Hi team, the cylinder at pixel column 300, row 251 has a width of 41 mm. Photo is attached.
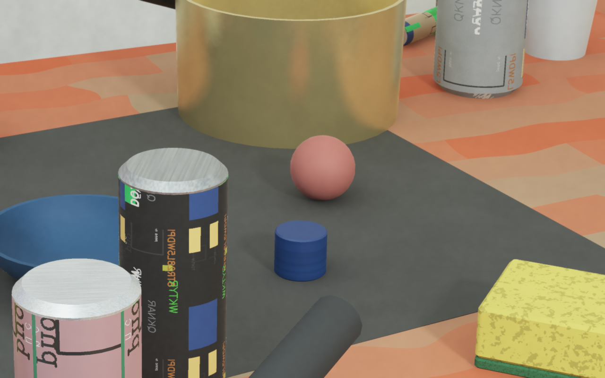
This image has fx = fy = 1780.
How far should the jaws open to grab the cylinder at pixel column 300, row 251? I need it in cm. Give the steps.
Actual span ≈ 4.1 cm, as given
Answer: 4.1 cm
